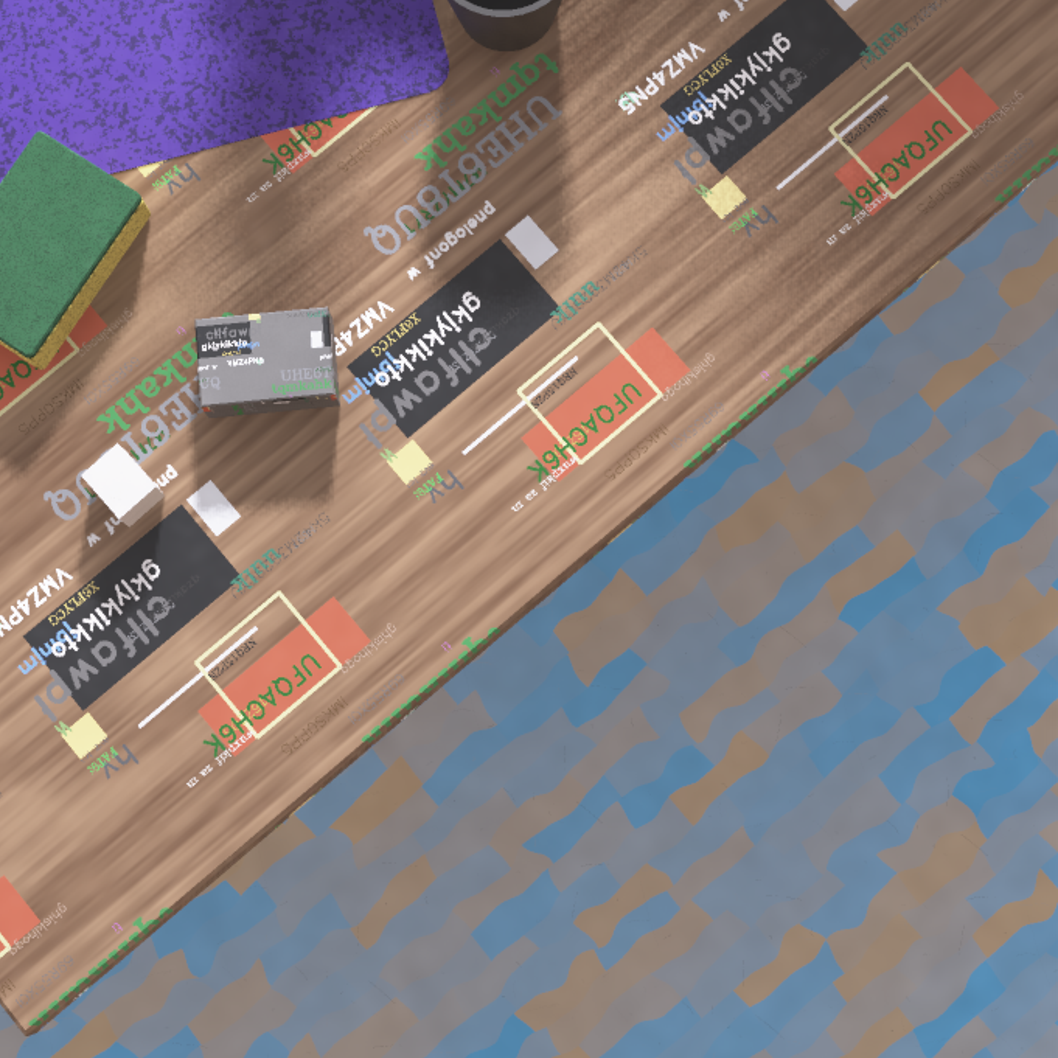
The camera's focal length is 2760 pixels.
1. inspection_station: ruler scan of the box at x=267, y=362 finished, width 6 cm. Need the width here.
6 cm
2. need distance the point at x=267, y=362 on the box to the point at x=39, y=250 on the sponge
~11 cm
